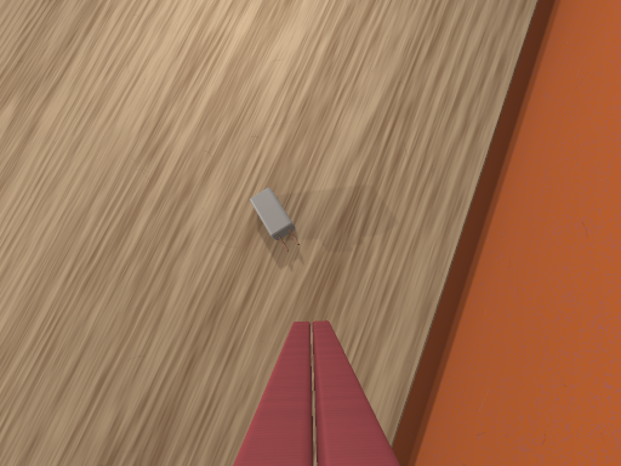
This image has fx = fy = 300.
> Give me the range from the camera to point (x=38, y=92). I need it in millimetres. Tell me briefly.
Measured from the camera, point (x=38, y=92) is 409mm away.
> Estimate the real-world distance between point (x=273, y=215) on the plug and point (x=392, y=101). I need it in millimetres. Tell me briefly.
A straight line from point (x=273, y=215) on the plug to point (x=392, y=101) would be 189mm long.
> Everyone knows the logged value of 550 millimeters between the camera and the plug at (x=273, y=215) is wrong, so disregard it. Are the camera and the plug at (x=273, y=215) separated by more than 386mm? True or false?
false
